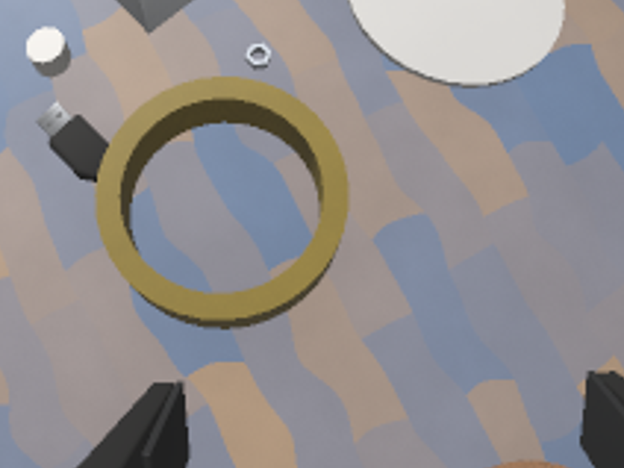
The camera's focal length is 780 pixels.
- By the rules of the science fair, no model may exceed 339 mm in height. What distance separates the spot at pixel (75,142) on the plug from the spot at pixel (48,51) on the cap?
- 43 mm.
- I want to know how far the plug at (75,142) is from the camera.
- 304 mm.
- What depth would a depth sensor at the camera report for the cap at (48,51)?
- 309 mm.
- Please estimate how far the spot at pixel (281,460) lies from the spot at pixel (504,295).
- 110 mm.
